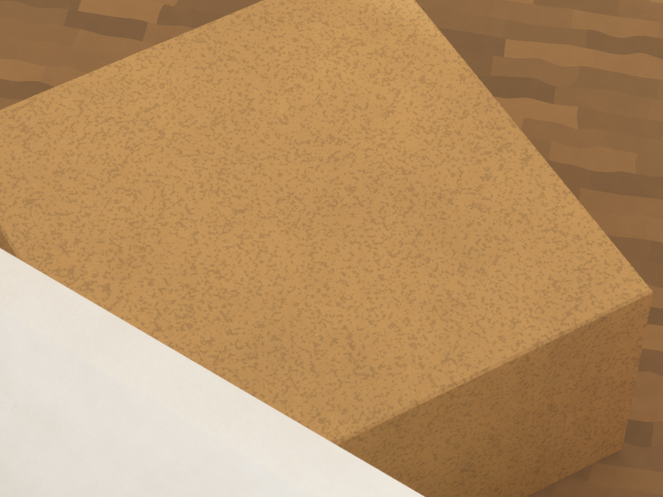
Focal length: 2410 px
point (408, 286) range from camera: 64.7 cm
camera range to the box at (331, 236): 65.7 cm
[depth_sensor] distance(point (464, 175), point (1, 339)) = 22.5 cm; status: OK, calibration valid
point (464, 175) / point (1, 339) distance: 22.5 cm
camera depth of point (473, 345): 64.3 cm
